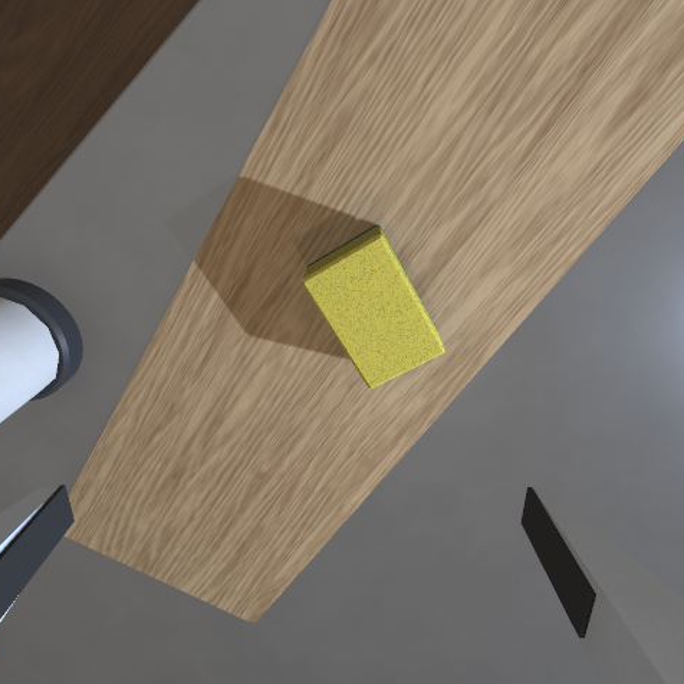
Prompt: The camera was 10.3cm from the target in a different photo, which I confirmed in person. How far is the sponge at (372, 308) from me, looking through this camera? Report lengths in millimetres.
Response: 292 millimetres

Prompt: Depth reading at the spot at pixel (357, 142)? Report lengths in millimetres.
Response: 293 millimetres

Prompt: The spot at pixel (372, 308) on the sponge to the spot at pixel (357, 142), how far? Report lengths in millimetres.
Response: 102 millimetres

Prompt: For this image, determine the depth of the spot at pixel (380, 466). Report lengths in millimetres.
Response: 385 millimetres

